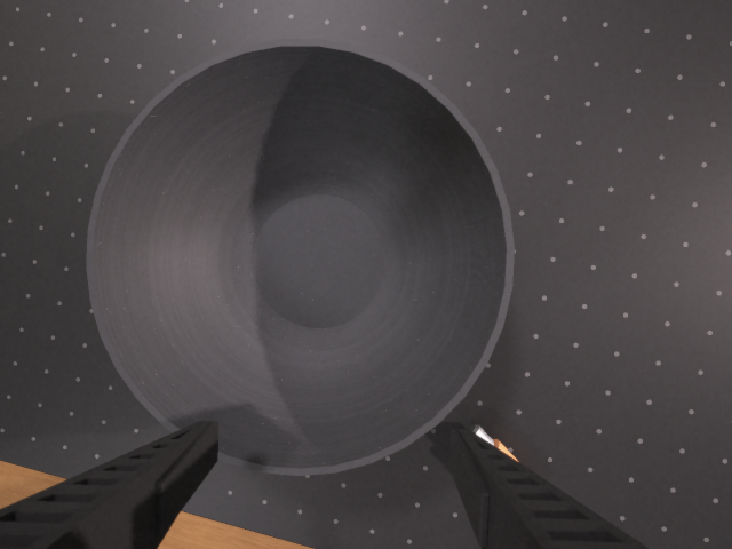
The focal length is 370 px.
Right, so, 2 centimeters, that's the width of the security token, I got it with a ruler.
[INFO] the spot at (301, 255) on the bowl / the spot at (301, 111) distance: 7 centimeters.
